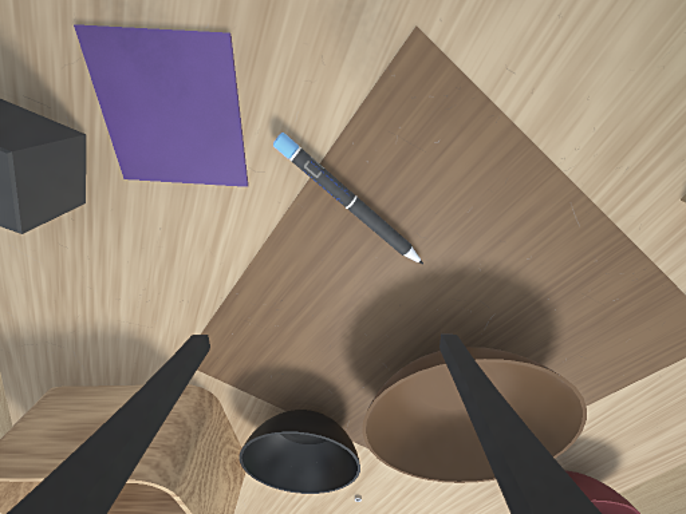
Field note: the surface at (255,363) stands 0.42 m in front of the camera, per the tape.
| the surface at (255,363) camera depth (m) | 0.42 |
